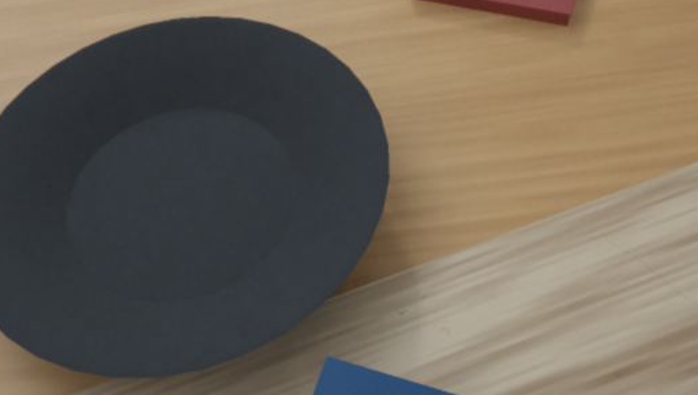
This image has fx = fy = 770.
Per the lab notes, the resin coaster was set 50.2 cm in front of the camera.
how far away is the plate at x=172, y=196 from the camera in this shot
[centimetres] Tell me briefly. Around 27.7 cm.
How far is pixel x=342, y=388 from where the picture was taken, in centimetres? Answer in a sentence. It's 20.5 cm away.
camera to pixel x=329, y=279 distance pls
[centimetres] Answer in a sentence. It's 23.6 cm away.
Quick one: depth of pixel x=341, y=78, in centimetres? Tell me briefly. About 28.3 cm.
